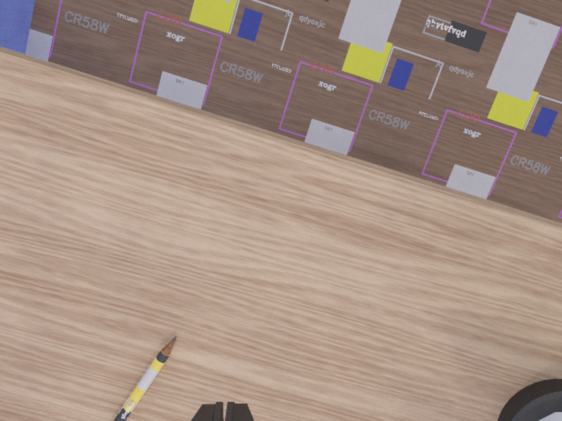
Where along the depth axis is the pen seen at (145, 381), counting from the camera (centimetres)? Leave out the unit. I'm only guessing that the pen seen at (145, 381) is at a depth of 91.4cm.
44
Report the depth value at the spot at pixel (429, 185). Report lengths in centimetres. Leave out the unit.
41.1
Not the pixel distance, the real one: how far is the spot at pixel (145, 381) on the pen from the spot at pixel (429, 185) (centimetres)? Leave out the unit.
27.1
